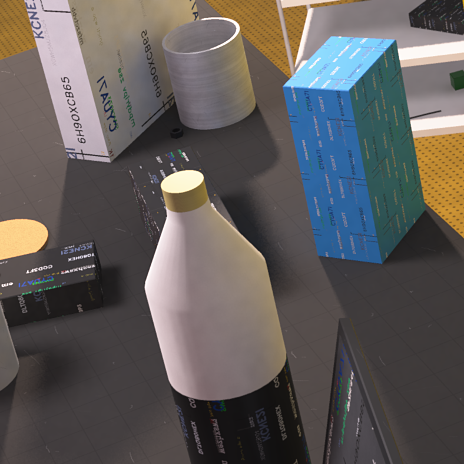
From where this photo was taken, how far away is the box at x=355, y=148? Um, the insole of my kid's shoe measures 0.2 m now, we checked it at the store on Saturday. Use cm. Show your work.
Actual span ≈ 21.0 cm
Endpoints: (334, 36), (374, 262)
Apparent span = √((374 - 334)² + (262 - 36)²) = 230 px
Focal length ≈ 1910 px
Distance = focal length × actual span / apparent span = 1910 × 21.0 / 230 = 174.4 cm
